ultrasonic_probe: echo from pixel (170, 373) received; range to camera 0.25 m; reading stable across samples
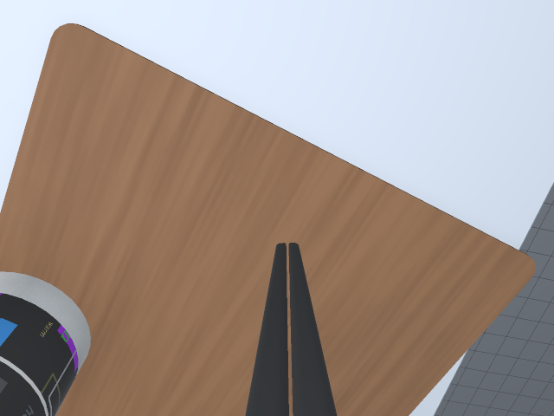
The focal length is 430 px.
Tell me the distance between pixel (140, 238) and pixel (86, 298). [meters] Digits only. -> 0.048
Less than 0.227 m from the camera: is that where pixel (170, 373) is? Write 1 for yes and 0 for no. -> 0
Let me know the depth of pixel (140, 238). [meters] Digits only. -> 0.214
